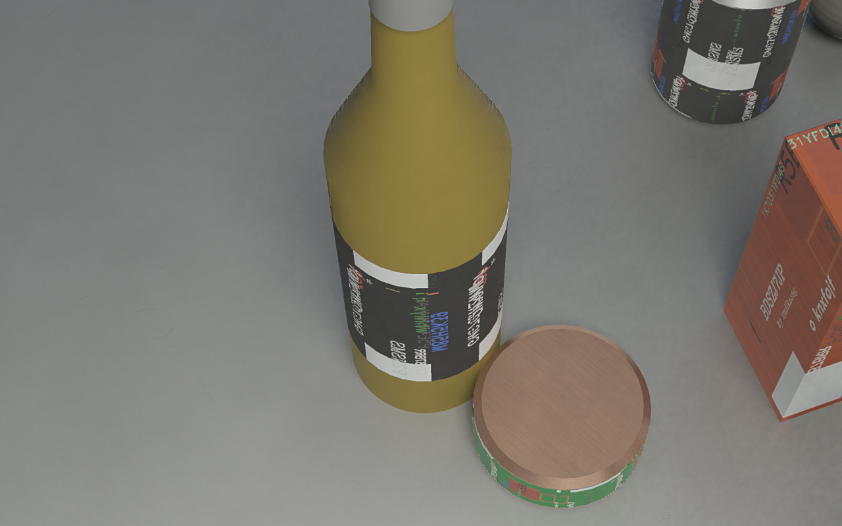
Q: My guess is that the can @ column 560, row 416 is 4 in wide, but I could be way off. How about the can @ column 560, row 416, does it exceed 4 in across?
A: no
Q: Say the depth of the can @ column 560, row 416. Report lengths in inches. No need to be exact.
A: 28
